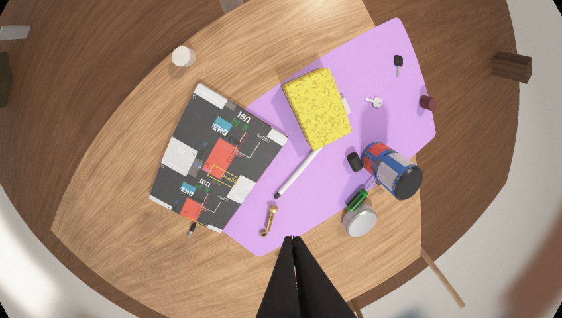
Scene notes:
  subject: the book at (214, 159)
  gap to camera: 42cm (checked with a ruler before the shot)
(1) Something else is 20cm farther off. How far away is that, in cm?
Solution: 62cm.
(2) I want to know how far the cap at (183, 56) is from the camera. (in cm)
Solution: 29.8cm.
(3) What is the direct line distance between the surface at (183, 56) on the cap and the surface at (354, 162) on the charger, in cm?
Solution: 45cm.
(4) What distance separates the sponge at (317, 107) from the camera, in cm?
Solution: 37.2cm.
